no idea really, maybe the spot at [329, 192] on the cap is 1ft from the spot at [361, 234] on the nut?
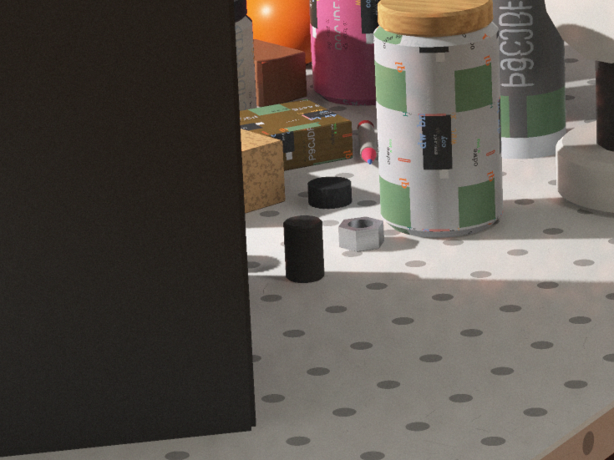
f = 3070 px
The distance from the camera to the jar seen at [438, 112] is 6.2ft.
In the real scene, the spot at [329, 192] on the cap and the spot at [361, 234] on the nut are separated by 0.3ft, point to point.
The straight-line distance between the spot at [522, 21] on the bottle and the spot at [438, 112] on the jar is 0.6ft.
